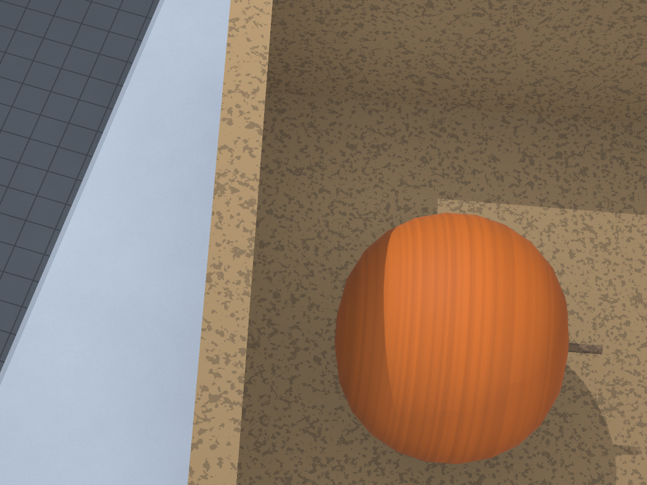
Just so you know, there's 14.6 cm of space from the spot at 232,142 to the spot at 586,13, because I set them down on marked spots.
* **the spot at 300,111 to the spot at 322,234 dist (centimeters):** 3.3
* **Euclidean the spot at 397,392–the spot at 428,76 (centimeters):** 9.7
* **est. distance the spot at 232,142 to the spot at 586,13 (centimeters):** 14.6
